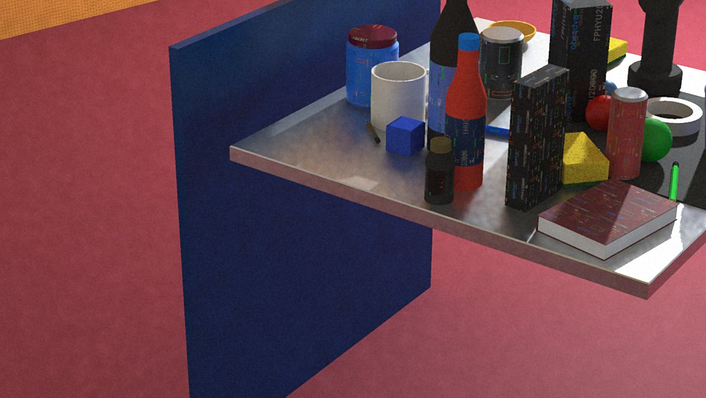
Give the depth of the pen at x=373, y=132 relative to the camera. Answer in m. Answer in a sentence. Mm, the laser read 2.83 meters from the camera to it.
The camera is separated from the pen at x=373, y=132 by 2.83 meters.
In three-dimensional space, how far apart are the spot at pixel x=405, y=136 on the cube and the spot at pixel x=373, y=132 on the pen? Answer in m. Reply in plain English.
Straight-line distance, the spot at pixel x=405, y=136 on the cube to the spot at pixel x=373, y=132 on the pen: 0.12 meters.
